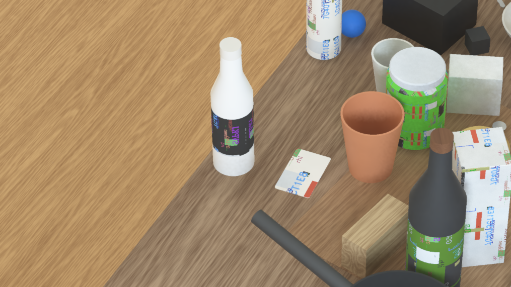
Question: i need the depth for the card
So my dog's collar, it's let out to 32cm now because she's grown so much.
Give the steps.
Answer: Physical size ≈ 5.4 cm
Edge pixels: (287, 164), (318, 181)
Size in the image = sqrt((318 - 287)^2 + (181 - 164)^2) = 35 px
Focal length ≈ 2220 px
Depth = focal length * physical size / size in the image = 2220 * 5.4 / 35 = 342.5 cm
